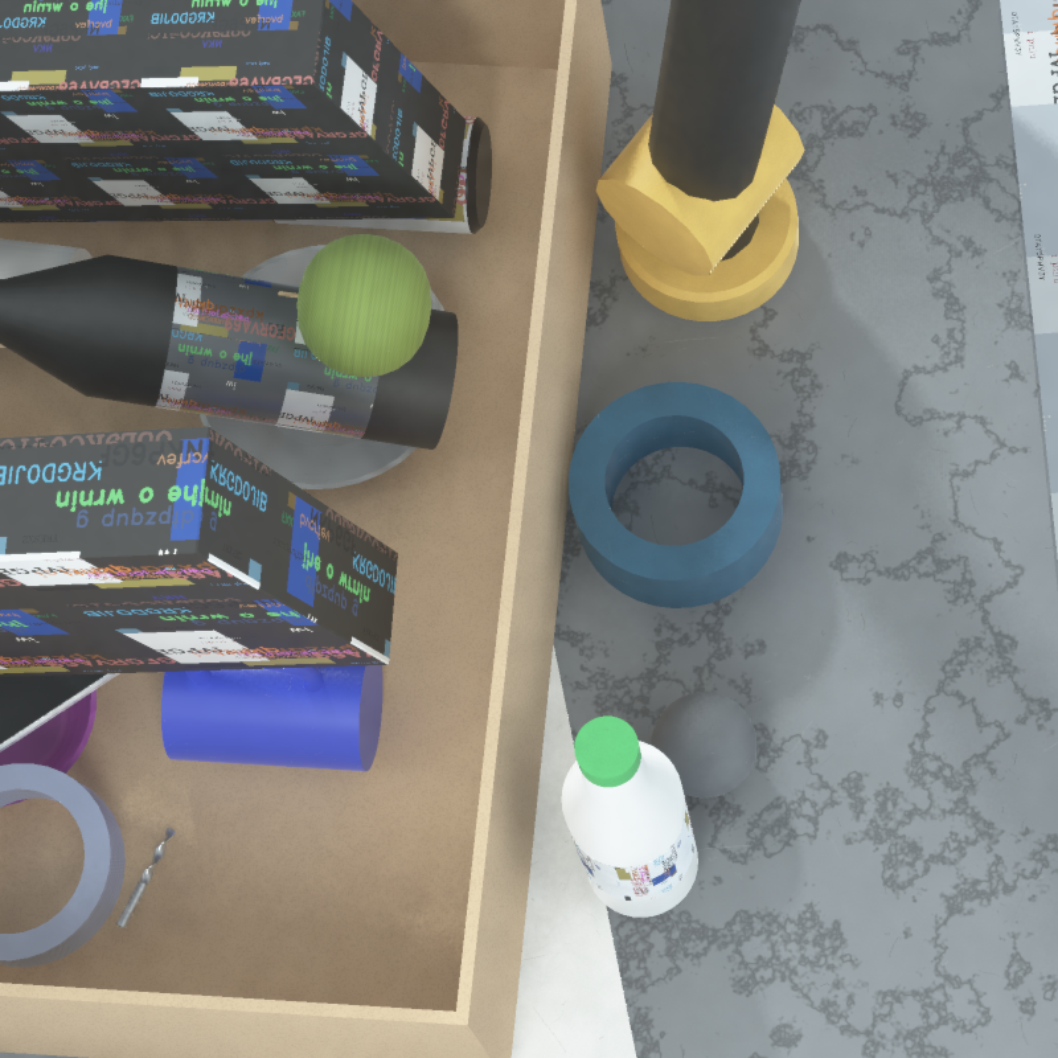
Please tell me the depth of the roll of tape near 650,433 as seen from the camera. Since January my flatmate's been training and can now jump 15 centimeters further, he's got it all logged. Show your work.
True size ≈ 11.3 cm
Opposite edges: (576, 520), (779, 469)
Size in the image = √((779 − 576)² + (520 − 469)²) = 209 px
Focal length ≈ 3060 px
Depth = focal length × true size ÷ size in the image = 3060 × 11.3 ÷ 209 = 165.4 cm
